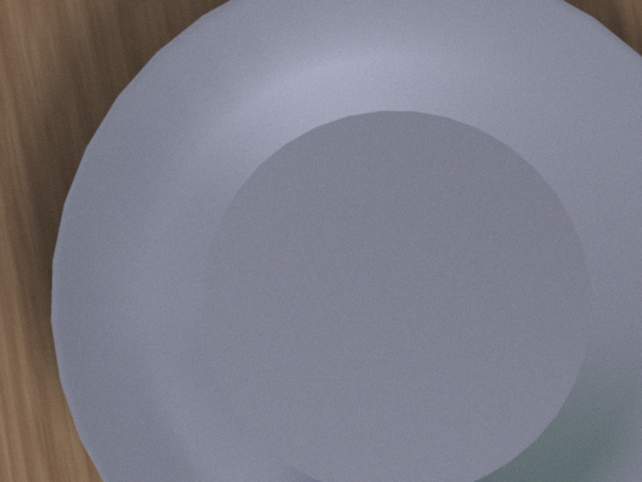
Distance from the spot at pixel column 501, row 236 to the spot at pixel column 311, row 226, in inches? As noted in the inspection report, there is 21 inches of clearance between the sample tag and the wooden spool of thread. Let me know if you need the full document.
2.6 inches.

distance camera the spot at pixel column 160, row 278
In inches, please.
30.8 inches.

